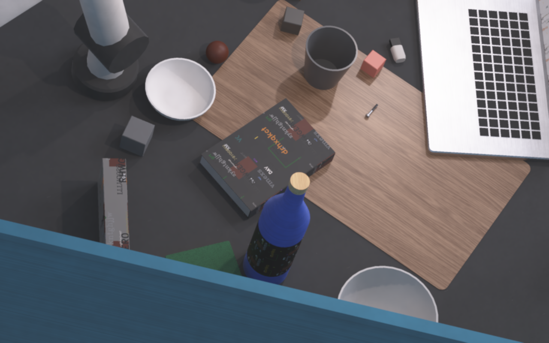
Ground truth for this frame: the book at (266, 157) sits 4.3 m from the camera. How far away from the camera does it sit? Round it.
4.3 m
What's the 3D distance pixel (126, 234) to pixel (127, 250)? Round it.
~0.5 m
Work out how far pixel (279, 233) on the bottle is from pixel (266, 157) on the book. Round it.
~0.4 m
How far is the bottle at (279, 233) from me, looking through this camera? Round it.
~4 m
